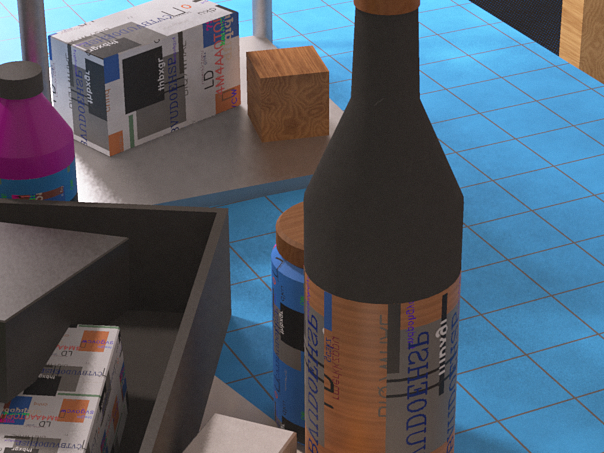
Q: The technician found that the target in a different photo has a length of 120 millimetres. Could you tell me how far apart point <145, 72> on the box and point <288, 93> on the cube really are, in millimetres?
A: 105 millimetres.
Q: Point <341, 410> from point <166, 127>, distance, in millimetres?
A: 500 millimetres.
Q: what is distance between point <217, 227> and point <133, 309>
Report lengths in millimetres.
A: 94 millimetres.
